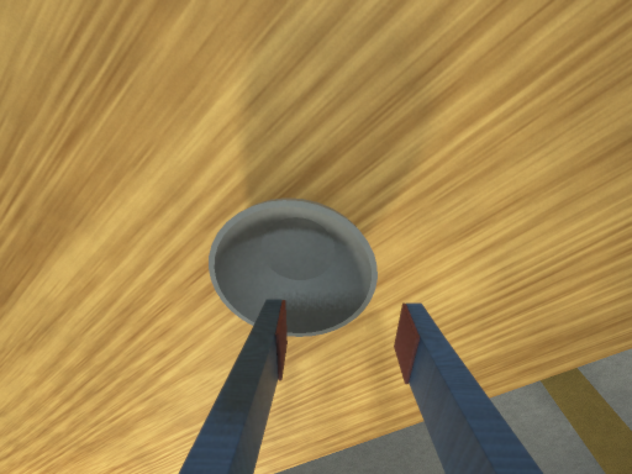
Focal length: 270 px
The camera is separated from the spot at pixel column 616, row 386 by 160.9 cm.
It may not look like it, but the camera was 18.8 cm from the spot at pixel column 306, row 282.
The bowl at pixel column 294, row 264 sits 18.2 cm from the camera.
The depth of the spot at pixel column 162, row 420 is 30 cm.
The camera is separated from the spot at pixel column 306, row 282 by 18.8 cm.
